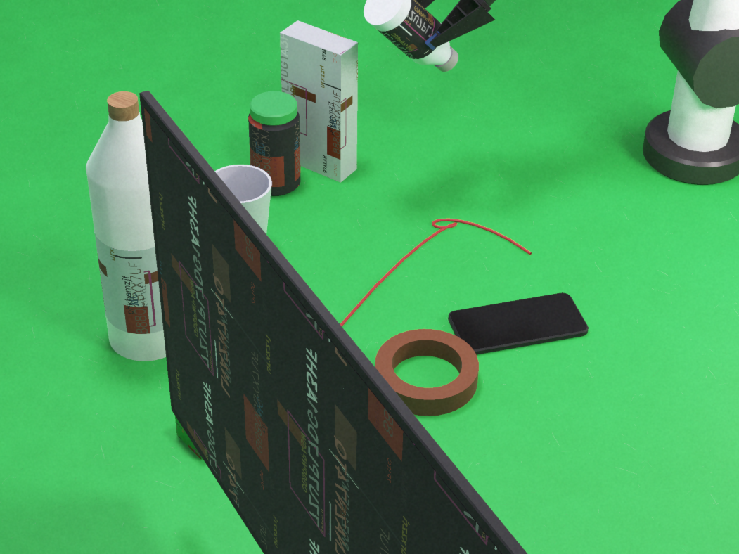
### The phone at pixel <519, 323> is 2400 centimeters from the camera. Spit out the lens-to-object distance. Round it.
Roughly 165 centimeters. The 2400 centimeters figure must have the wrong number or unit.

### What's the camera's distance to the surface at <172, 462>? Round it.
about 149 centimeters

